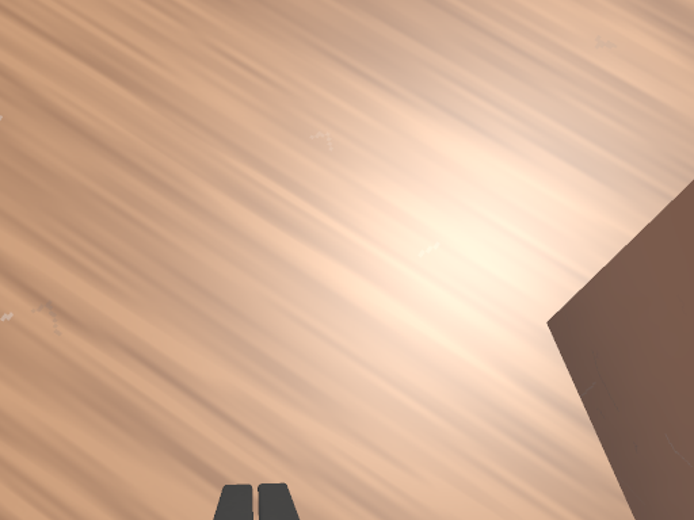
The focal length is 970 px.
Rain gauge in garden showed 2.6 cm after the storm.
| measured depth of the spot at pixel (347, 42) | 17 cm |
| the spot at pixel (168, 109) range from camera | 16.4 cm |
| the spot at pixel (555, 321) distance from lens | 15.3 cm |
